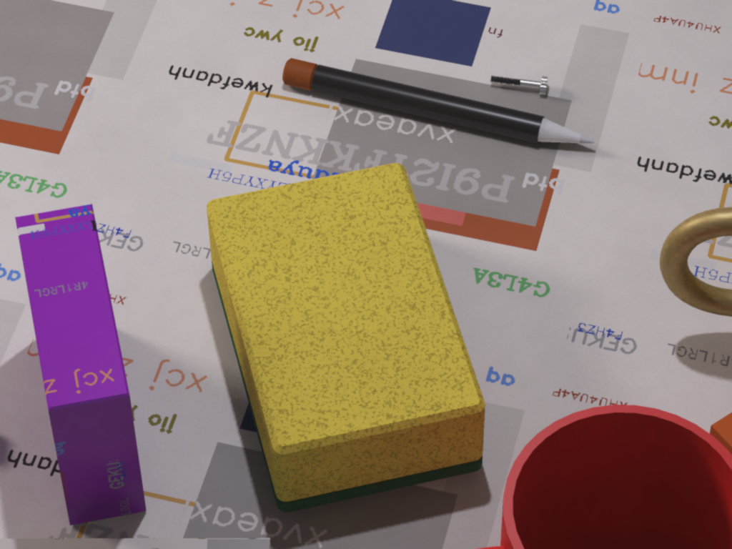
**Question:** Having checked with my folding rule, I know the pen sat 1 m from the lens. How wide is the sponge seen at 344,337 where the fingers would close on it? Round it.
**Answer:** 0.08 m wide.

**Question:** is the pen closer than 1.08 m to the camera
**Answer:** yes

